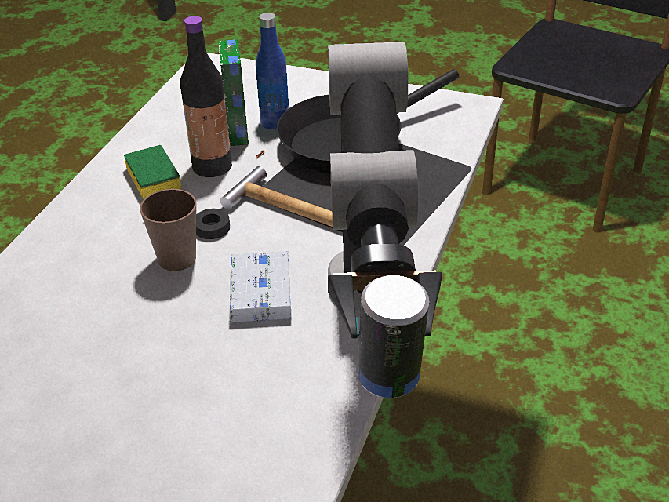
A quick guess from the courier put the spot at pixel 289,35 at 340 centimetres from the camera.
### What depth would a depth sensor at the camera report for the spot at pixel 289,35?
About 395.5 centimetres from the camera.

